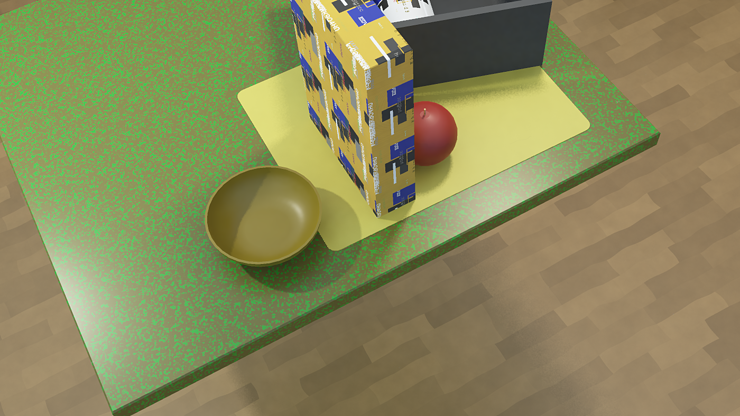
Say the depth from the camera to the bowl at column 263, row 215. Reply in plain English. It's 44.3 inches away.
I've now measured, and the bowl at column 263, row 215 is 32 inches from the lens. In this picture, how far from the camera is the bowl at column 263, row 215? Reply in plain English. 32 inches.
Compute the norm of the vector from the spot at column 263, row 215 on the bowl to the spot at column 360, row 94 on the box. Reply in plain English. It comes to 7.3 inches.
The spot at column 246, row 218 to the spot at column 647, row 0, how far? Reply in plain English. Straight line: 44.3 inches.
